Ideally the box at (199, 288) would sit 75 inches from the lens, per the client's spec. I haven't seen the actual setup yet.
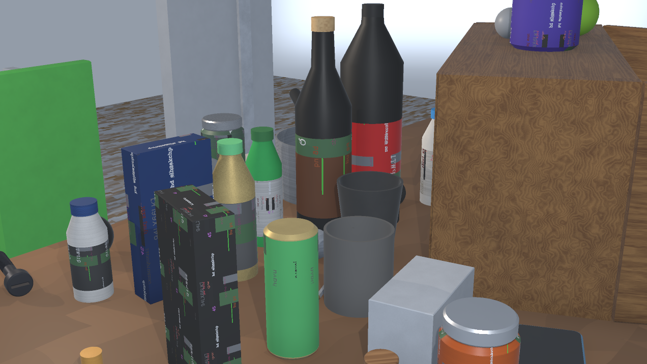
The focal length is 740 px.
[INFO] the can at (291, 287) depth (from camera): 27.8 inches
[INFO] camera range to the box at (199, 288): 24.4 inches
